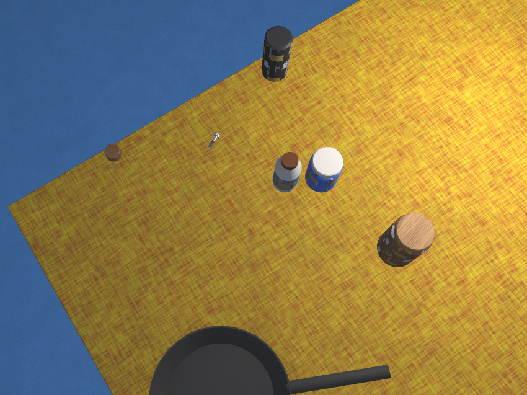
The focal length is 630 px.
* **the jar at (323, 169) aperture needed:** 5.8 centimeters
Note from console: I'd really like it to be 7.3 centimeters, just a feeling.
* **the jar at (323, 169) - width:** 5.8 centimeters
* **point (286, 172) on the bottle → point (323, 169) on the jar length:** 6.7 centimeters
